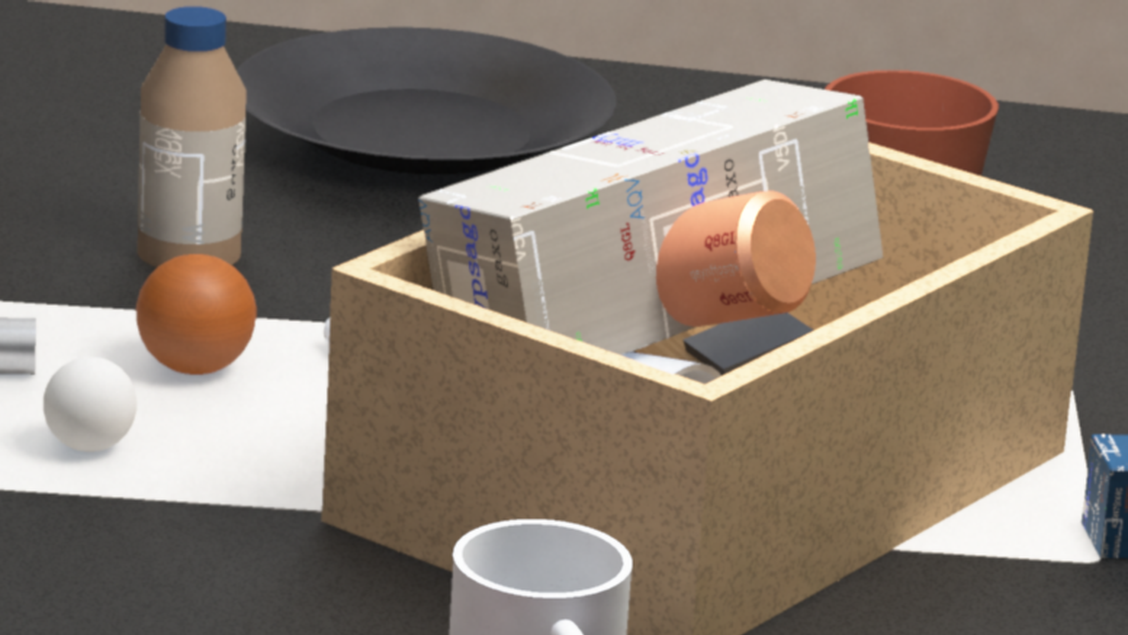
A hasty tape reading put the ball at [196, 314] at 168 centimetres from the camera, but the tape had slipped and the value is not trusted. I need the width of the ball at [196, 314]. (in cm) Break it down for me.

Depth ≈ 215.8 cm
Endpoints: (137, 314), (254, 314)
Span in pixels = 254 - 137 = 117 px
Focal length ≈ 4620 px
Physical span = depth · span in pixels / focal length = 215.8 · 117 / 4620 = 5.5 cm
